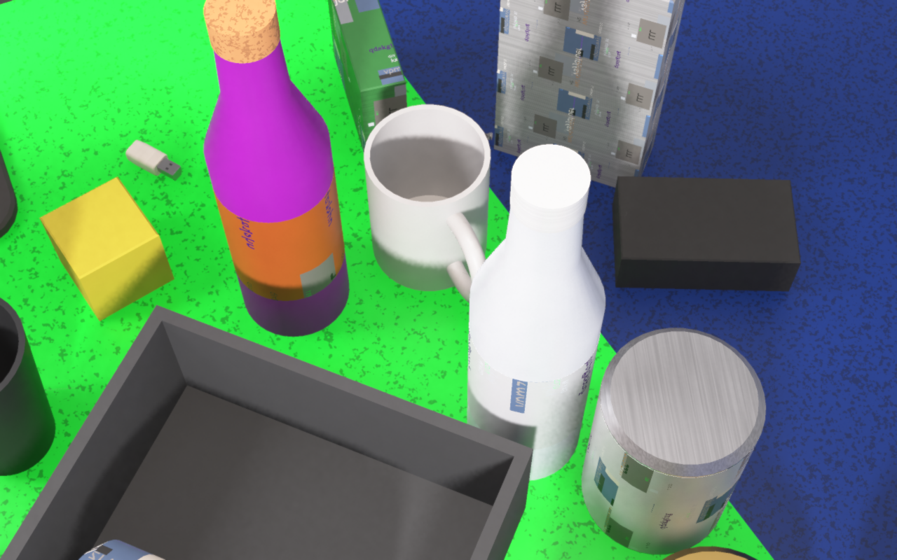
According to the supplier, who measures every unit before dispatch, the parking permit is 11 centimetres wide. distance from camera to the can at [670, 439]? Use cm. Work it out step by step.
Physical size ≈ 7.2 cm
Opposite edges: (596, 406), (740, 476)
Apparent size = √((740 - 596)² + (476 - 406)²) = 160 px
Focal length ≈ 1320 px
Depth = focal length · physical size / apparent size = 1320 · 7.2 / 160 = 59.4 cm
